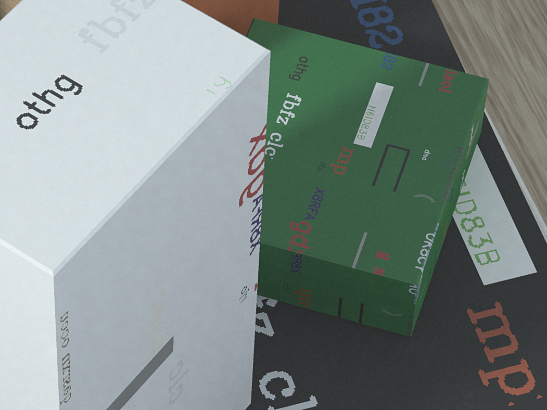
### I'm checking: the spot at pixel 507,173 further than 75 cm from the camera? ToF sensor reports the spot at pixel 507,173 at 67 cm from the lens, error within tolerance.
No

